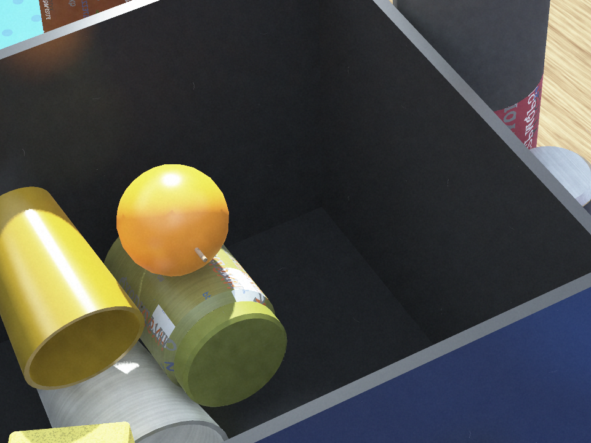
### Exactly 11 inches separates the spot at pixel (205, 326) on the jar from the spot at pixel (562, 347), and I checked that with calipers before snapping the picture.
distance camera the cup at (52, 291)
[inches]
56.1

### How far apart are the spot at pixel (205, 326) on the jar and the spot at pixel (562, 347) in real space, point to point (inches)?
11

